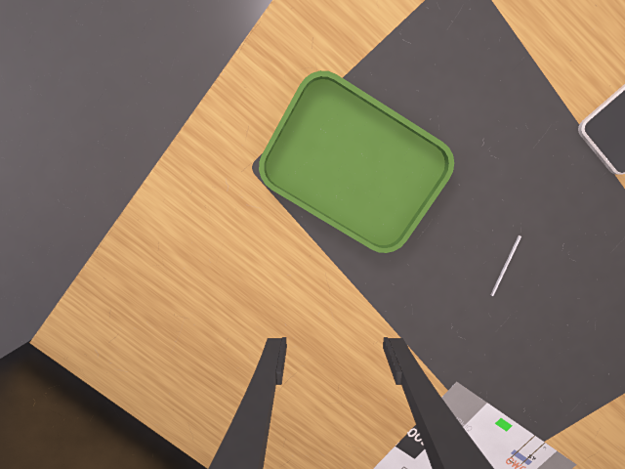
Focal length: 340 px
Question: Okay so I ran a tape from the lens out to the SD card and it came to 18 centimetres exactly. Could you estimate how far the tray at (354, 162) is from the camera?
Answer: 38 centimetres.

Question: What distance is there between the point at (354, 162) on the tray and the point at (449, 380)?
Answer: 30.6 centimetres.

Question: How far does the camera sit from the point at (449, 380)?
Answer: 43.9 centimetres.

